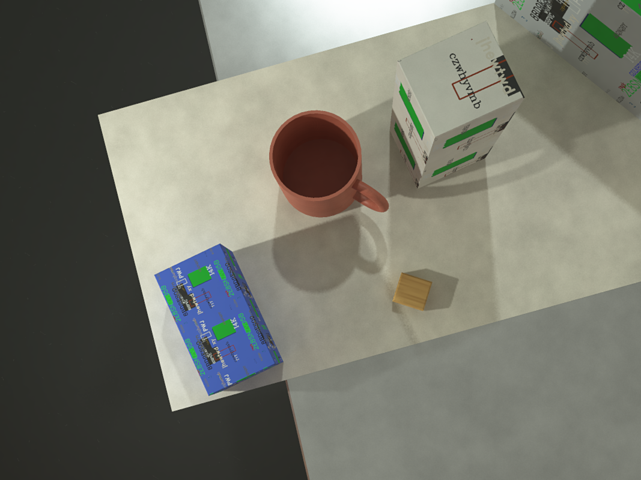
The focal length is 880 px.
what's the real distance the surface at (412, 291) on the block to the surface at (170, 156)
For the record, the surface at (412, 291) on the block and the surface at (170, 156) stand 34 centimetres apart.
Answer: 34 centimetres
